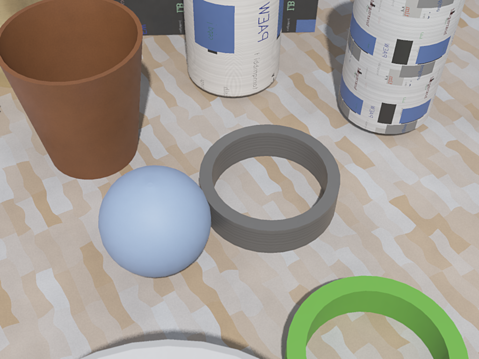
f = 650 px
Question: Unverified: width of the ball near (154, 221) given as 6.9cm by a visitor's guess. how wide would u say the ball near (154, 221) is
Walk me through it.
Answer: Depth ≈ 37.7 cm
Opposite edges: (98, 221), (210, 221)
Apparent span = 210 - 98 = 112 px
True span = depth × apparent span / focal length = 37.7 × 112 / 650 = 6.5 cm
